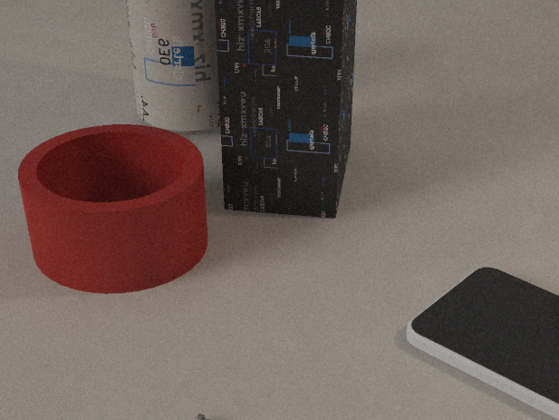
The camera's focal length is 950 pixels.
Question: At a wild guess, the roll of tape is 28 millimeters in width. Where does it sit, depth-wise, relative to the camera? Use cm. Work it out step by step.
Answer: Physical span ≈ 9.0 cm
Opposite edges: (25, 215), (205, 201)
Span in the image = √((205 - 25)² + (215 - 201)²) = 181 px
Distance from the camera = focal length · physical span / span in the image = 950 · 9.0 / 181 = 47.2 cm
